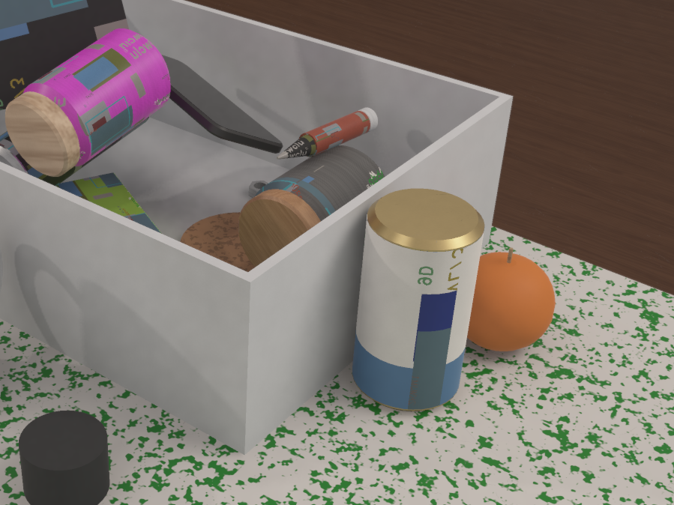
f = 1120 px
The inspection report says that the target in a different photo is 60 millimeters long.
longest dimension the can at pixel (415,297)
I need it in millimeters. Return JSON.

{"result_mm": 133}

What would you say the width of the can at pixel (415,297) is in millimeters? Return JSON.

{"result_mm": 64}

